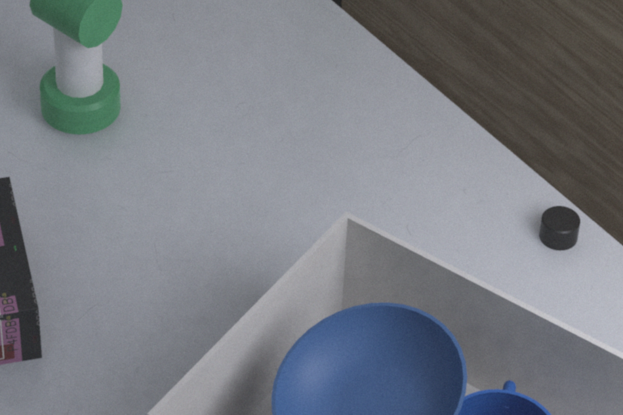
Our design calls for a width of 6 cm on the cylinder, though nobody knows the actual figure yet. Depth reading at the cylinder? The camera is separated from the cylinder by 195 cm.
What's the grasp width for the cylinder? For the cylinder, the width is 3 cm.
